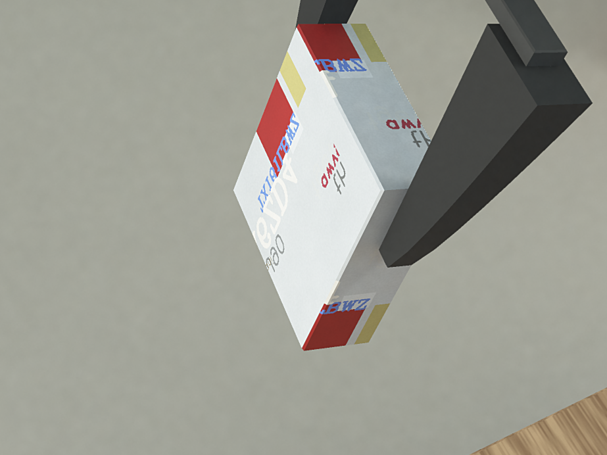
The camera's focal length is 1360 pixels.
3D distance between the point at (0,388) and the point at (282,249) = 1.083 metres.
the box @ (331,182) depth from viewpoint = 0.451 metres.
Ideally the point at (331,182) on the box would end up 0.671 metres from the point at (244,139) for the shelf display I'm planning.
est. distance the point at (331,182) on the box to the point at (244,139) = 1.216 metres.
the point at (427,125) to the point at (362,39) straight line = 1.148 metres.
